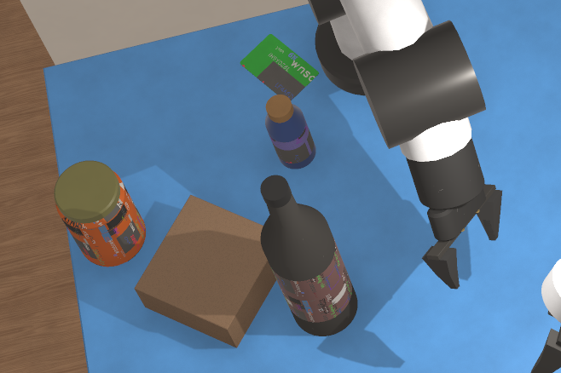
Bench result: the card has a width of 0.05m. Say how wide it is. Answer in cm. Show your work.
True size = 5.0 cm (your figure)
There's nothing to calculate: the width is 5.0 cm.
